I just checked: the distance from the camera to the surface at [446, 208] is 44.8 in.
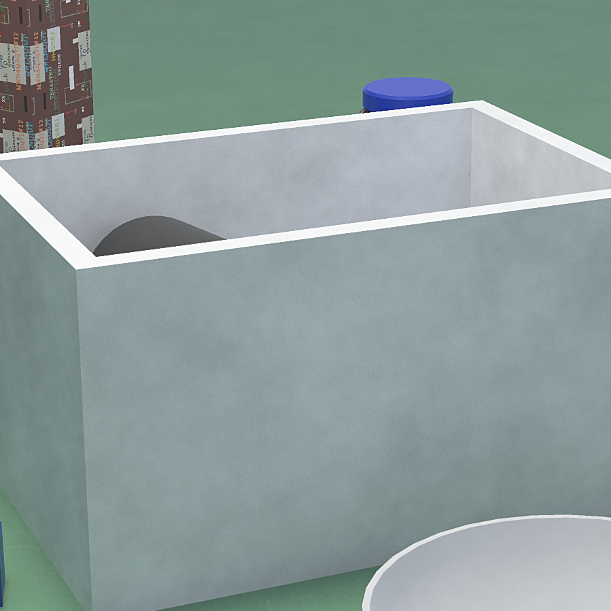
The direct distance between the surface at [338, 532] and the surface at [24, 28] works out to 16.3 in.
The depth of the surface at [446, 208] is 44.8 in.
